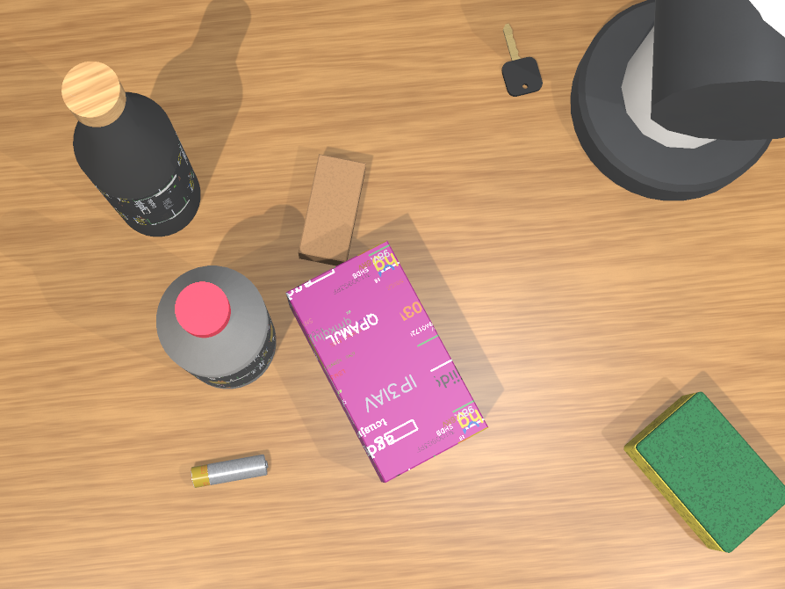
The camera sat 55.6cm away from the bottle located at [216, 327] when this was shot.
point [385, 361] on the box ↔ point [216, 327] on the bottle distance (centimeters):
12
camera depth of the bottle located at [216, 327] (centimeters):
55.6
